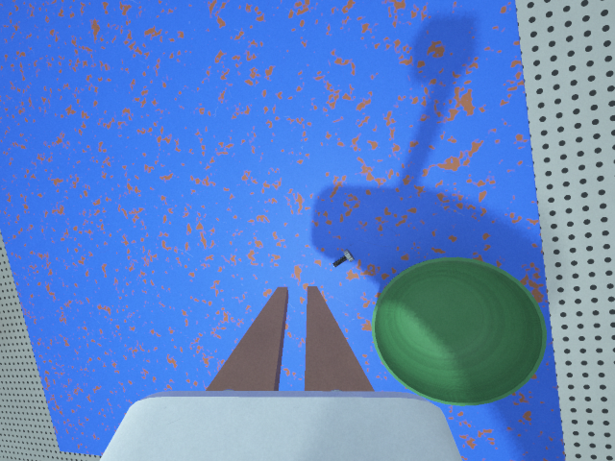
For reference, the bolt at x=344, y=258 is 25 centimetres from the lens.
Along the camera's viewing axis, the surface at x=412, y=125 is 23 centimetres out.
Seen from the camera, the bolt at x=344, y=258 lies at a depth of 25 centimetres.
